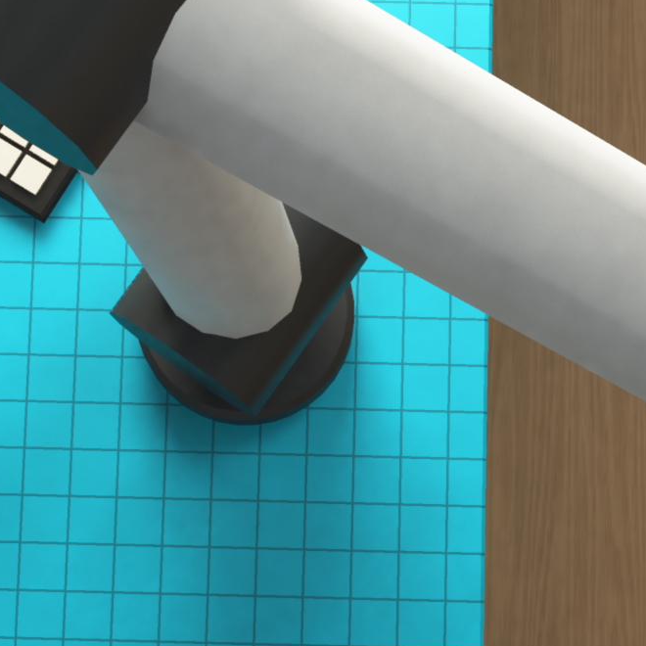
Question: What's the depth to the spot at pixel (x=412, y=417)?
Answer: Approx. 122.7 cm.

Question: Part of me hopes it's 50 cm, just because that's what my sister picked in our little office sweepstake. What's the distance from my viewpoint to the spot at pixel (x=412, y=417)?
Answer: Approx. 122.7 cm.

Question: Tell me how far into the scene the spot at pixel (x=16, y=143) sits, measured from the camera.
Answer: Approx. 123.6 cm.

